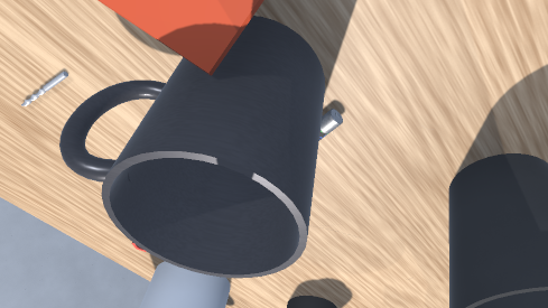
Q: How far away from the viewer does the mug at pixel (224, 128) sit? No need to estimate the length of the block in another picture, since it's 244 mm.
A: Roughly 127 mm from the viewpoint.
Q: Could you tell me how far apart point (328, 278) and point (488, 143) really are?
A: That's roughly 202 mm.
